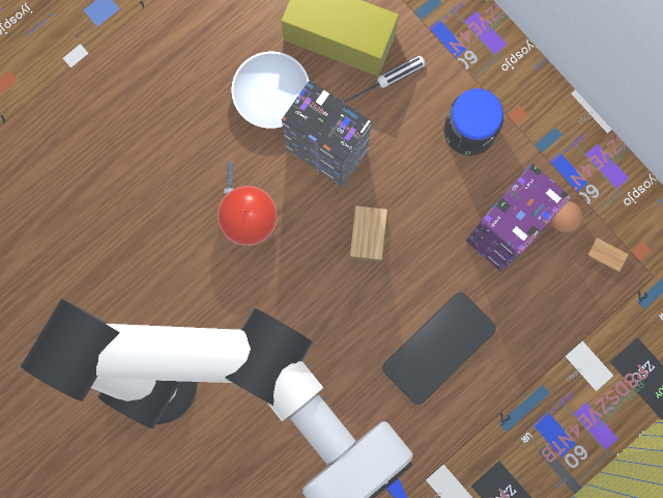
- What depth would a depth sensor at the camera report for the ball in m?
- about 1.65 metres
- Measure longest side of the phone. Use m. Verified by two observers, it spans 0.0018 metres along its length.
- About 0.15 metres, going by the photo. Is 0.0018 metres a typo?
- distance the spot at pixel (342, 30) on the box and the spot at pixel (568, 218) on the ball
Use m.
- about 0.39 metres
